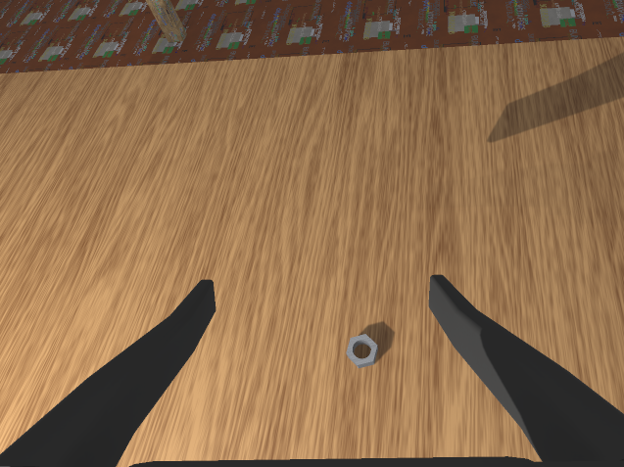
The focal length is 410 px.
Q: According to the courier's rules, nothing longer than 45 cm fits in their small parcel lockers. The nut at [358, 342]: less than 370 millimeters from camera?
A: yes
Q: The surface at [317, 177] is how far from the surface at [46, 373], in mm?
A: 231 millimeters
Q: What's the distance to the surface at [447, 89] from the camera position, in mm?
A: 334 millimeters
